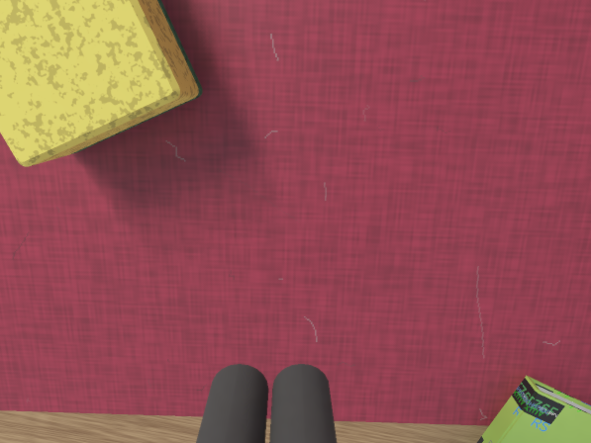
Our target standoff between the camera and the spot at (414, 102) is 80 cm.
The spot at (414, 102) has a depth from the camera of 19 cm.
